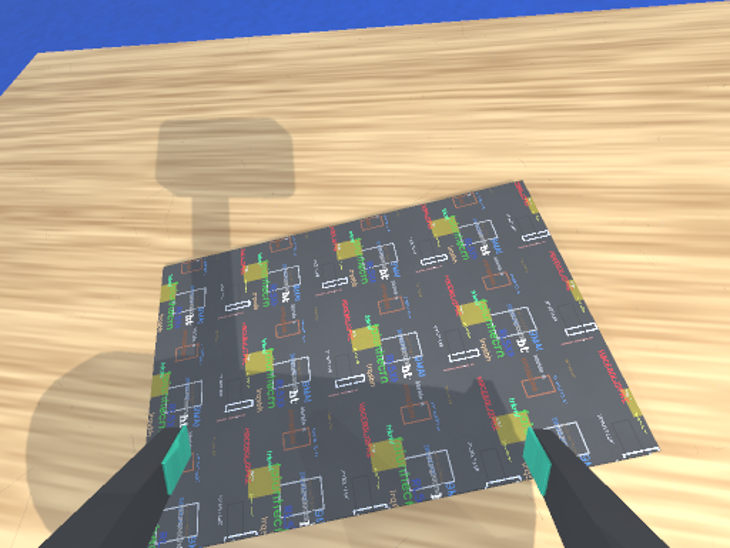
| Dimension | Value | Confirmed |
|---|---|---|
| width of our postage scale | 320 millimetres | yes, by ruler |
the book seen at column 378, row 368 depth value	189 millimetres
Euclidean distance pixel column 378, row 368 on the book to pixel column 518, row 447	64 millimetres
